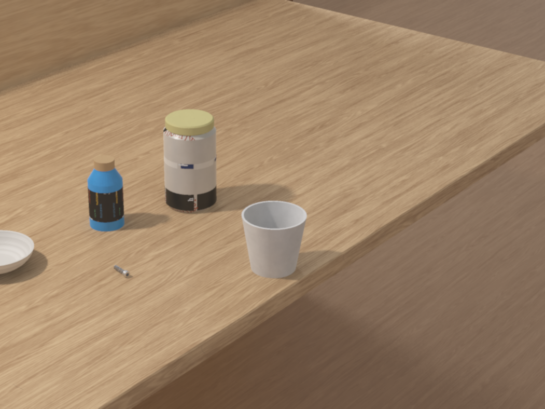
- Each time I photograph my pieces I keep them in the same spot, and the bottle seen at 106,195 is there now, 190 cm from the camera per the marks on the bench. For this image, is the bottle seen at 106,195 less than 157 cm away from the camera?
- Nope.
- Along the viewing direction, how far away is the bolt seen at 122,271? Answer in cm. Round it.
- Approximately 180 cm.
